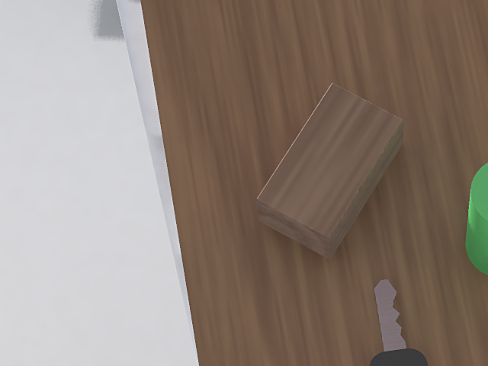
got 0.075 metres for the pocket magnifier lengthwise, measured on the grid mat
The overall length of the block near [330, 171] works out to 0.059 metres.
